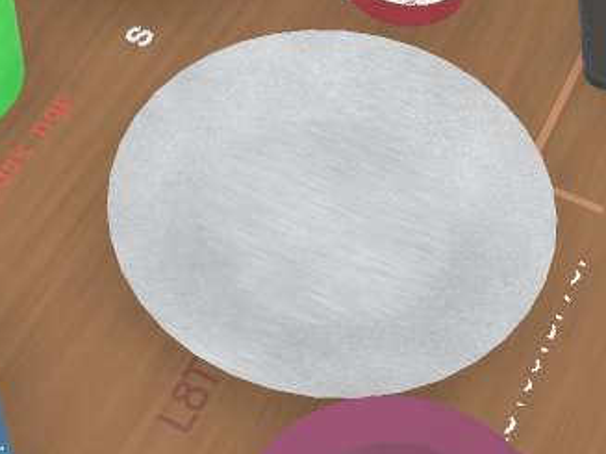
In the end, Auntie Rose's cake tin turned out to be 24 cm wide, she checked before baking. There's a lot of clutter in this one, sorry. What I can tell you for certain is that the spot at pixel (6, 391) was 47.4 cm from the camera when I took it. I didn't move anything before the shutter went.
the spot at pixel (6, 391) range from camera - 47.4 cm
